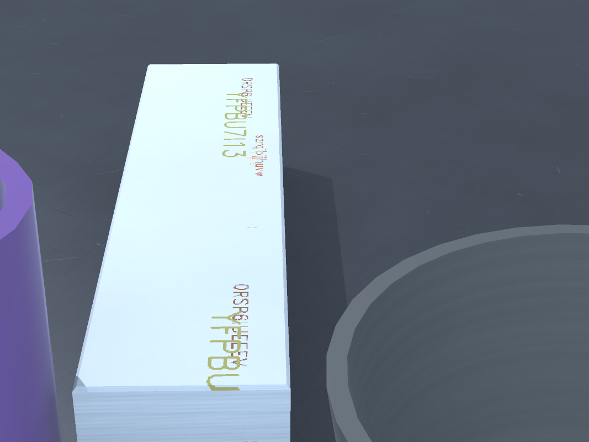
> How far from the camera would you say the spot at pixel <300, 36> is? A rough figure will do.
Approximately 54 cm.
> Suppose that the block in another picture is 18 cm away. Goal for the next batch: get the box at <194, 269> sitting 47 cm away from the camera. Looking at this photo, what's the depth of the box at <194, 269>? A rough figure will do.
Approximately 28 cm.
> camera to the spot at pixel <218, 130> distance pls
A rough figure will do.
Approximately 35 cm.
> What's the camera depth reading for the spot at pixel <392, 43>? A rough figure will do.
Approximately 53 cm.
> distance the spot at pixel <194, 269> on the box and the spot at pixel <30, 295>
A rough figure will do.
Approximately 6 cm.
